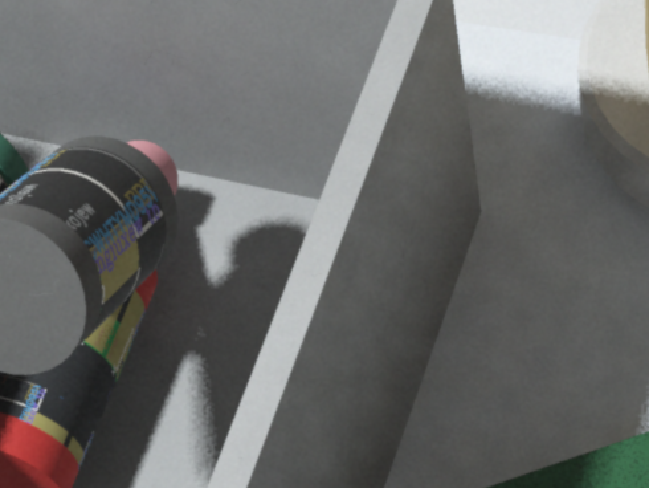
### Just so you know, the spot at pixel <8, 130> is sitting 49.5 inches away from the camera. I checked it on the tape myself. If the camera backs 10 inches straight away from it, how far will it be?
59.5 inches

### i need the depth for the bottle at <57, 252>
38.5 inches

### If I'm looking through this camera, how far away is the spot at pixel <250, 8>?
42.9 inches

